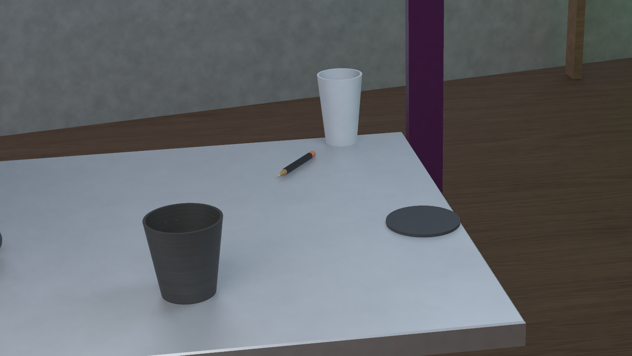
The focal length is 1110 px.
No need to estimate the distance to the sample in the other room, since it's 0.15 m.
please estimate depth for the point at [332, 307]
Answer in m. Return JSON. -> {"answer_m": 1.173}
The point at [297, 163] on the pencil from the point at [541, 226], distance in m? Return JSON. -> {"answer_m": 1.758}
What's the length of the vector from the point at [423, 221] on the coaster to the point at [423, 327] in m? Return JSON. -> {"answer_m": 0.265}
